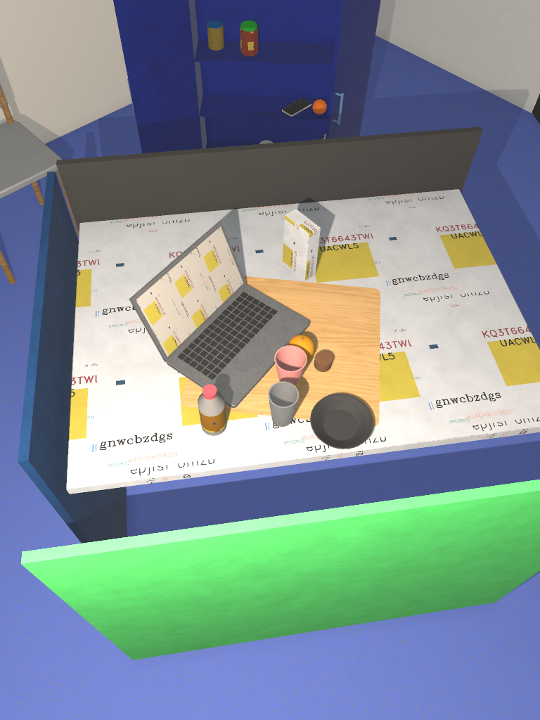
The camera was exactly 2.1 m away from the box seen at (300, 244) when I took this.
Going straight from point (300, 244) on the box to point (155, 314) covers 0.58 m.
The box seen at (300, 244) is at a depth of 2.1 m.
